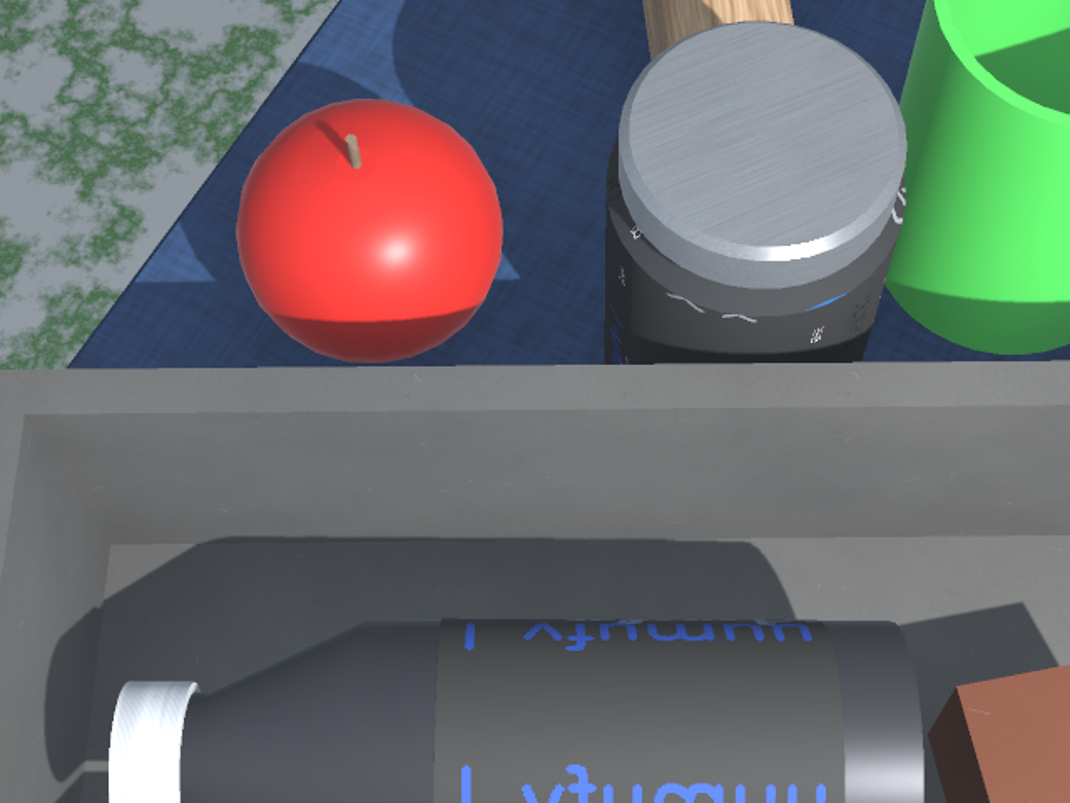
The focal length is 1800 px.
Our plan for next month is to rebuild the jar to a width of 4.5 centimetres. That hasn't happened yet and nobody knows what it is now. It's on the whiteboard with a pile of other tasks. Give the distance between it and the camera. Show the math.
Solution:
Physical size ≈ 6.2 cm
Edges: (606, 193), (905, 193)
Apparent size = 905 - 606 = 299 px
Distance from the camera = focal length · physical size / apparent size = 1800 · 6.2 / 299 = 37.3 cm
